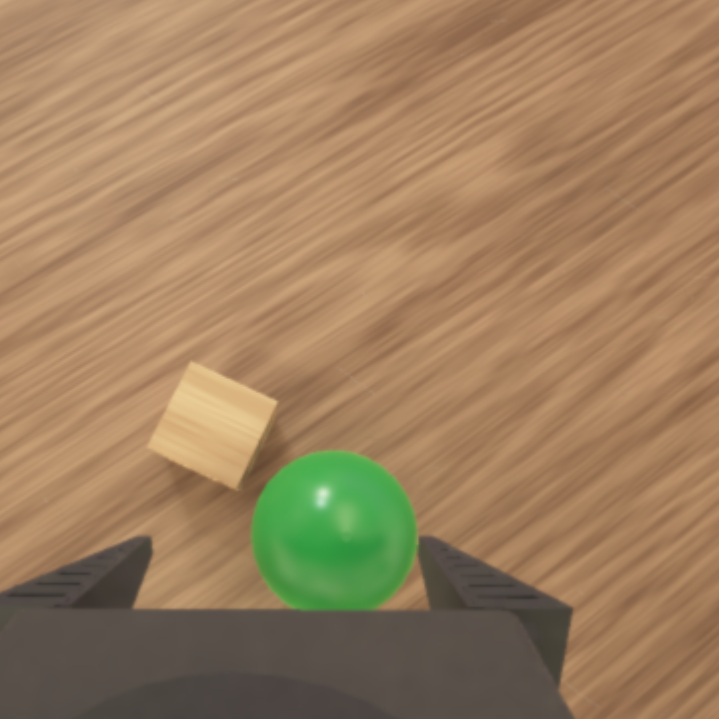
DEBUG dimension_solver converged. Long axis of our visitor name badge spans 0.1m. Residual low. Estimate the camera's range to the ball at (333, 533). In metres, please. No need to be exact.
Approx. 0.15m
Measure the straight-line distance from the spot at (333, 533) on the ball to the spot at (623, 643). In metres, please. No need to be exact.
Approx. 0.15m
